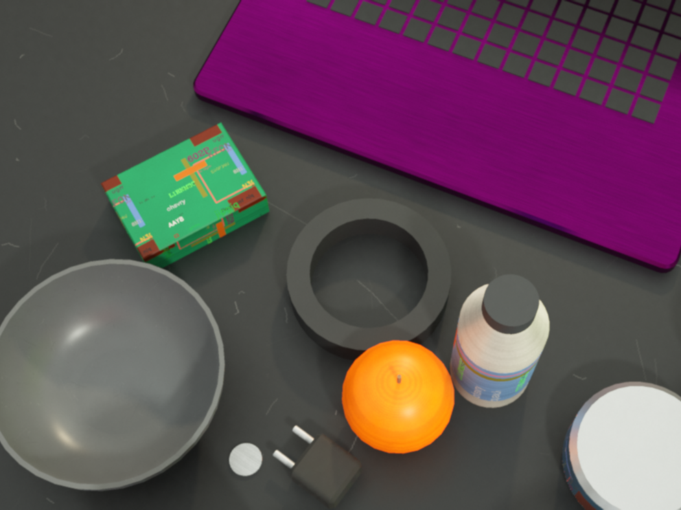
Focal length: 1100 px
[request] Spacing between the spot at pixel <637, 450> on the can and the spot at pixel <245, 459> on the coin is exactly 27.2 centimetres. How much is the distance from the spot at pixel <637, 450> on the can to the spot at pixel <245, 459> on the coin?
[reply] 27.2 centimetres
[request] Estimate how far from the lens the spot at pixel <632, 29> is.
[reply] Approximately 90.8 centimetres
